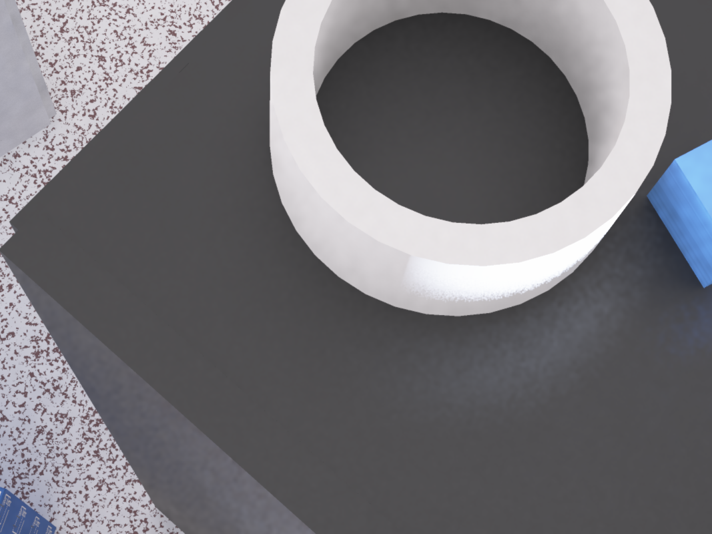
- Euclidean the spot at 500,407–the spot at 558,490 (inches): 1
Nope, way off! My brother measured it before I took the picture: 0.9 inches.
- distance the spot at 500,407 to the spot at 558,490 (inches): 0.9
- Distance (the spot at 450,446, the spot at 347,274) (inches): 1.8
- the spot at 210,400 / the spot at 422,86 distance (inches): 3.6
